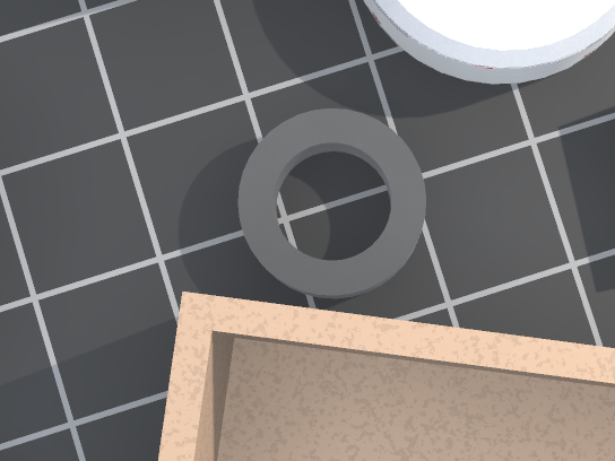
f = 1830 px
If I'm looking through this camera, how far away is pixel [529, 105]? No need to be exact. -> 51 centimeters
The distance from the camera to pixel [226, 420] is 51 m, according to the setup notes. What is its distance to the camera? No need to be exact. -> Roughly 51 centimeters. The 51 m figure must have the wrong number or unit.
